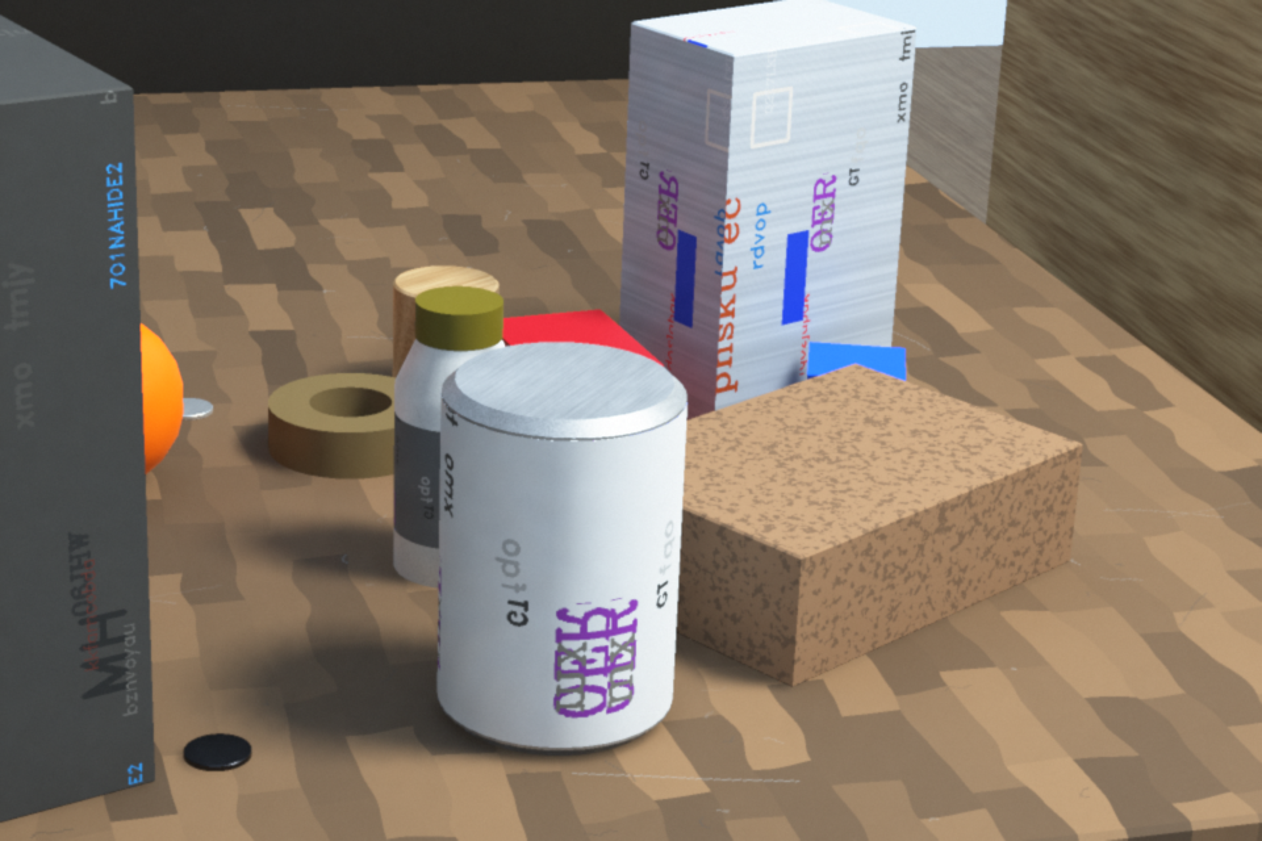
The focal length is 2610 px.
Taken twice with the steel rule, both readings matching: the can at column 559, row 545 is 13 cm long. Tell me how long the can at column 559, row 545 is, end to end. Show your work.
Real size ≈ 13.0 cm (your figure)
No estimate is needed, so the answer is 13.0 cm.
